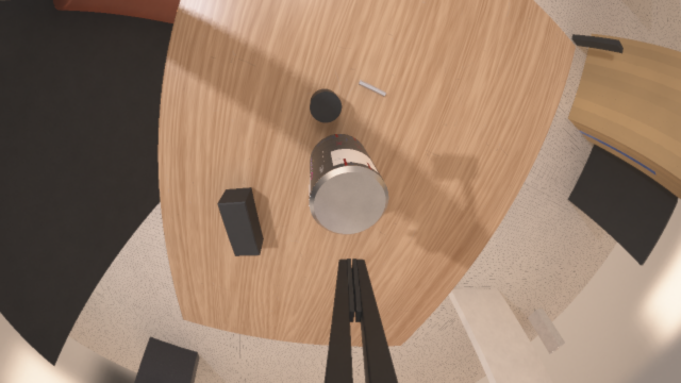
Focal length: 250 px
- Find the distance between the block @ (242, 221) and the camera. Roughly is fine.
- Roughly 30 centimetres.
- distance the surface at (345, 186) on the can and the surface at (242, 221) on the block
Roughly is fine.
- Roughly 16 centimetres.
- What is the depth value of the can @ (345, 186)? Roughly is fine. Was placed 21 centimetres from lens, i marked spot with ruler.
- 21 centimetres.
